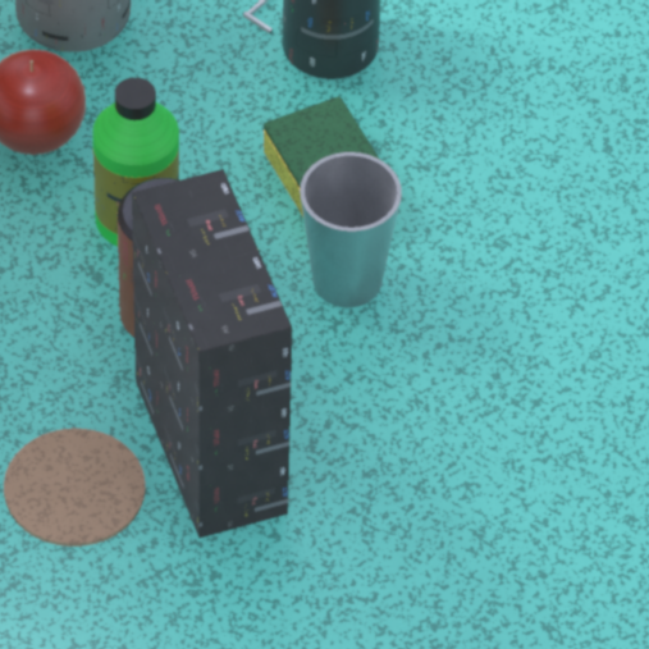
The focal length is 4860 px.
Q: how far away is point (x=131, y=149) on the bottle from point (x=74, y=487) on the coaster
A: 0.25 metres.
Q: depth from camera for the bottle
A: 3.5 metres.
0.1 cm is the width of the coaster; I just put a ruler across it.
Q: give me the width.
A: 0.1 cm can't be right. It looks like about 0.1 metres.
